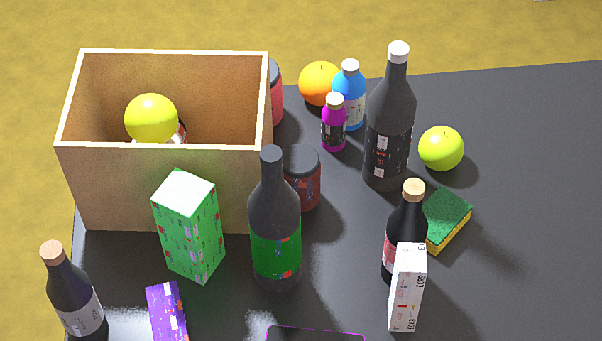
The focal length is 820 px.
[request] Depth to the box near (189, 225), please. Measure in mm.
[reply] 1157 millimeters
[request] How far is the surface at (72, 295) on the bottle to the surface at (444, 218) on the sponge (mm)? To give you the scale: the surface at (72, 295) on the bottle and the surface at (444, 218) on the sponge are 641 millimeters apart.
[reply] 641 millimeters
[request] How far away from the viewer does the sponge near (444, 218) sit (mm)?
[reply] 1442 millimeters
